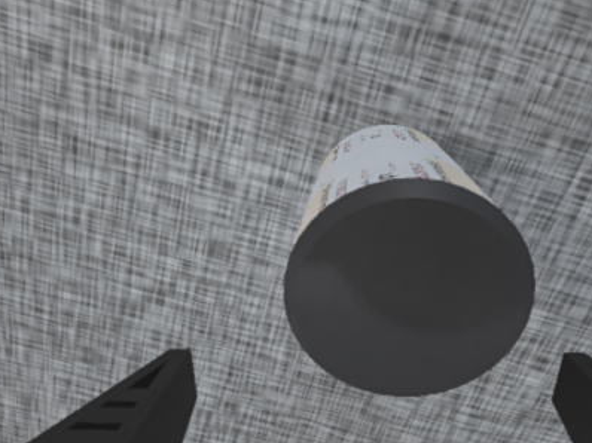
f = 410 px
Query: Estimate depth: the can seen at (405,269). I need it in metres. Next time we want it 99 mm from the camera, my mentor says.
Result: 0.112
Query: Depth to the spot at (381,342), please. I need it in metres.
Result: 0.121
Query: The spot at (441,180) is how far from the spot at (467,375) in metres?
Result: 0.061
